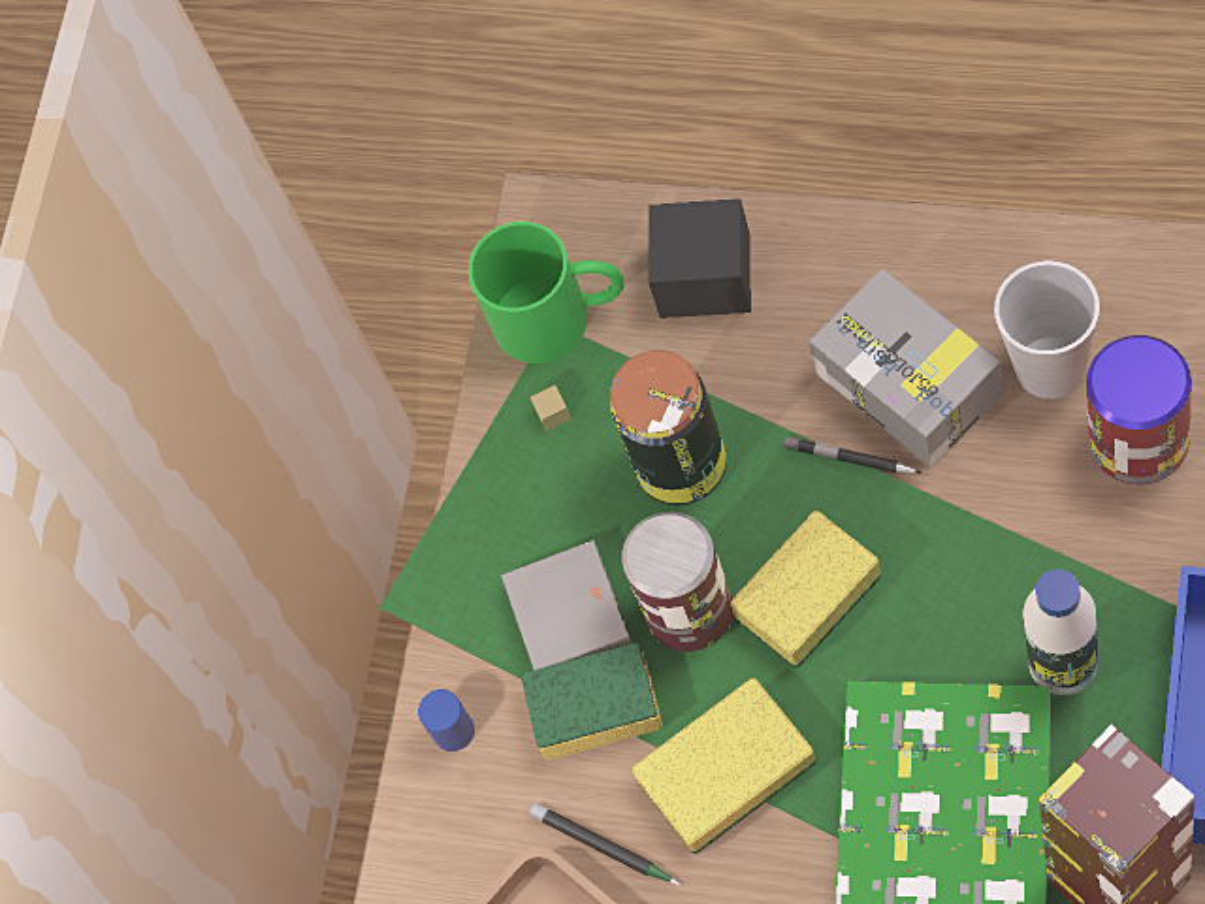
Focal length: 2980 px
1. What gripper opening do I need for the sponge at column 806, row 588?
0.2 feet
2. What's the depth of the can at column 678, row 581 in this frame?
6.9 feet
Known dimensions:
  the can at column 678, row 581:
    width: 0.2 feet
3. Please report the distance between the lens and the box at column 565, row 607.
7.2 feet
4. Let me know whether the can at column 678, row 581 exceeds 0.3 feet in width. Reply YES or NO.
NO
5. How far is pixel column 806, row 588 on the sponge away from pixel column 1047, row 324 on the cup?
0.9 feet
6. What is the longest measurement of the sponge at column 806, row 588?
0.3 feet
